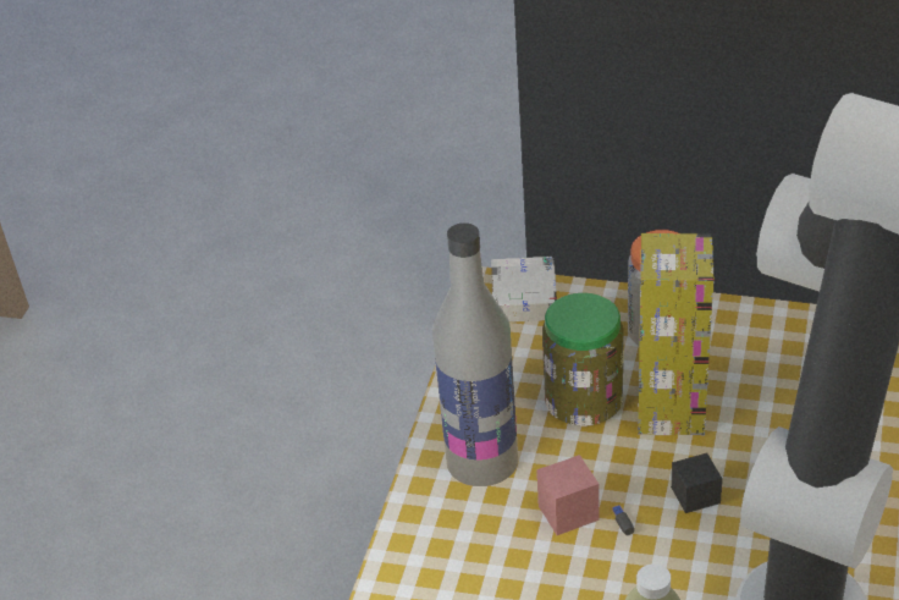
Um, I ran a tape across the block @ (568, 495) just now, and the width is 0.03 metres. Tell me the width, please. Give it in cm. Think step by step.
True span ≈ 3.0 cm (from the question)
Answer: 3.0 cm
